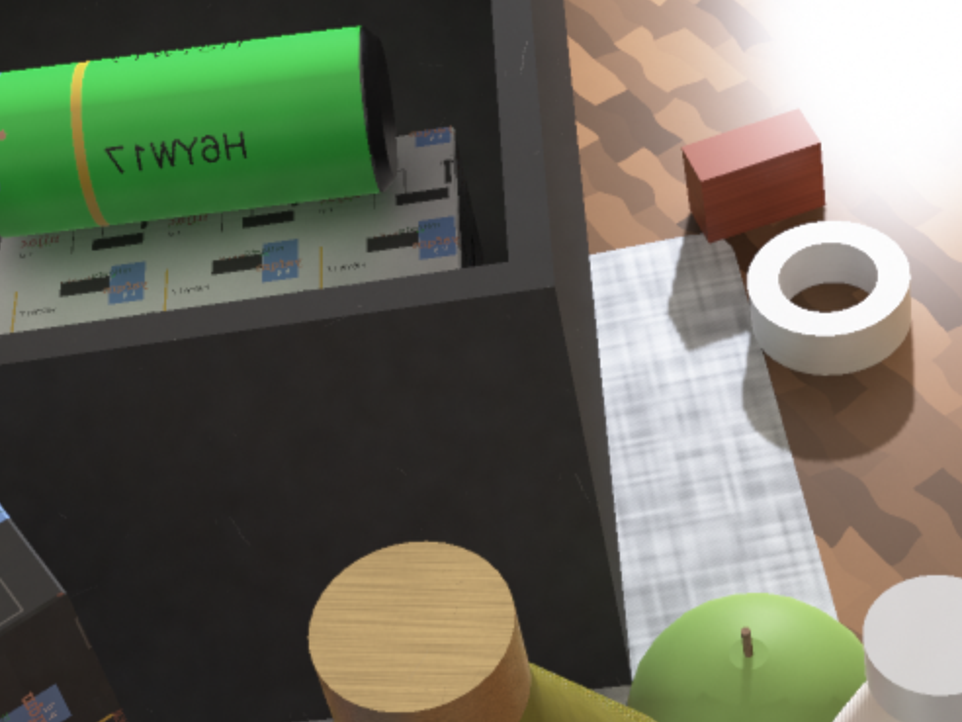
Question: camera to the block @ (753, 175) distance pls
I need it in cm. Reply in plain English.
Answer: Its depth is about 79.1 cm.

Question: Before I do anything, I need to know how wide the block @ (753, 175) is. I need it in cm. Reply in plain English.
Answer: Roughly 4.6 cm.

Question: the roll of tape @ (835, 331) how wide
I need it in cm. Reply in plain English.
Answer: Probably around 5.1 cm.

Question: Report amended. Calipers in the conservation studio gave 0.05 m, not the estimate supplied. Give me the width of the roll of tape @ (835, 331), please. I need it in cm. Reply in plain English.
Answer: 5 cm, going by the figure you gave.

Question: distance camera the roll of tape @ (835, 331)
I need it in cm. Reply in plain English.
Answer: It's 73.5 cm away.

